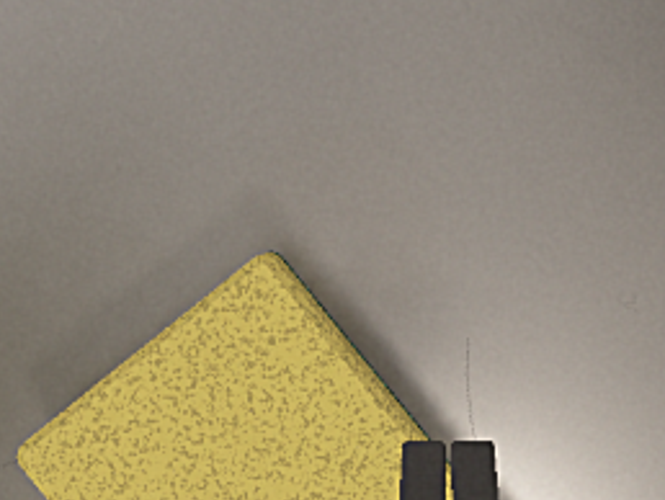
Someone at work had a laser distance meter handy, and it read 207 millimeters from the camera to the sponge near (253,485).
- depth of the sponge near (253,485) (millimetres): 207
